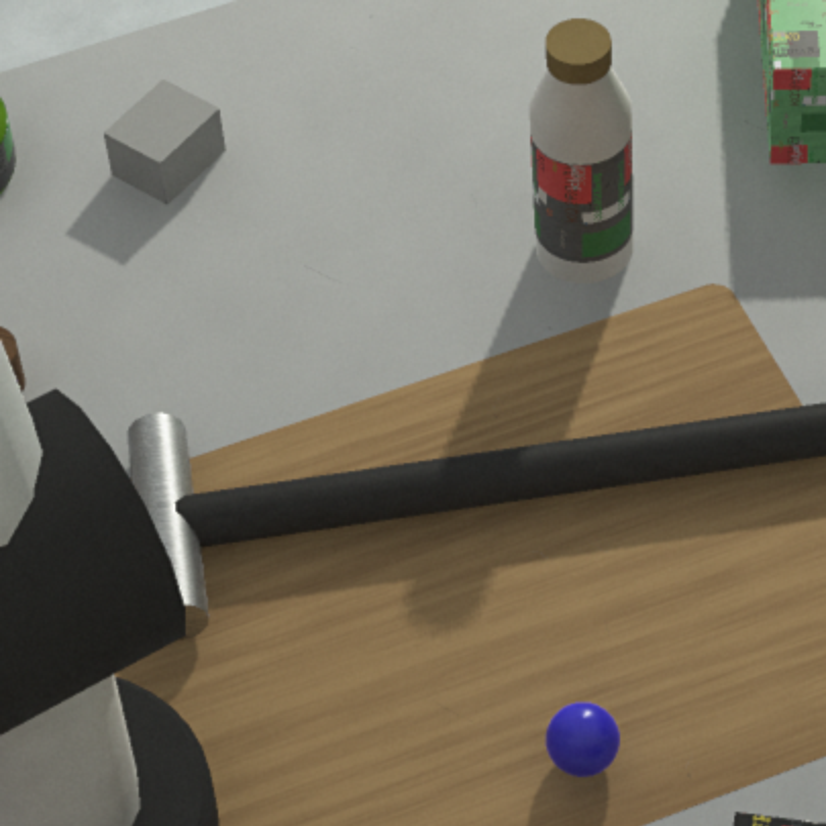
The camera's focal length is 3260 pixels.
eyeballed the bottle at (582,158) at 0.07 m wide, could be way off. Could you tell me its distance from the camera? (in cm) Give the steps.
Real size: about 4.6 cm
Opposite edges: (532, 151), (632, 149)
Size in the image = sqrt((632 - 532)^2 + (151 - 149)^2) = 100 px
Depth = focal length * real size / size in the image = 3260 * 4.6 / 100 = 150.0 cm
